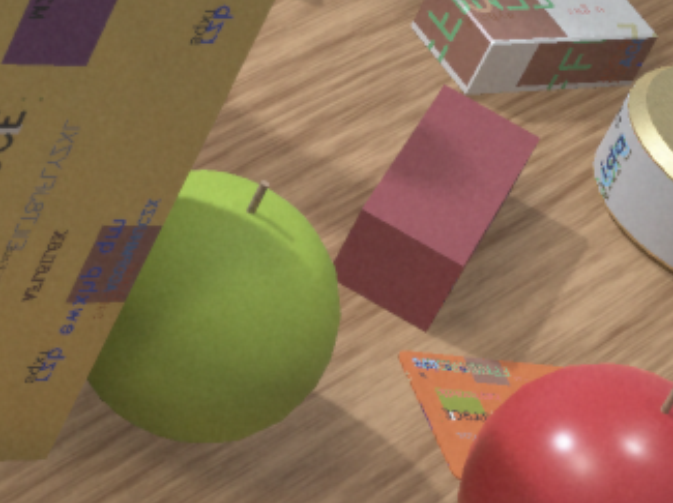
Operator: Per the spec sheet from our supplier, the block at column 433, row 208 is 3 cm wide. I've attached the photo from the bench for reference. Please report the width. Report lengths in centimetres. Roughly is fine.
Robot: 3 cm
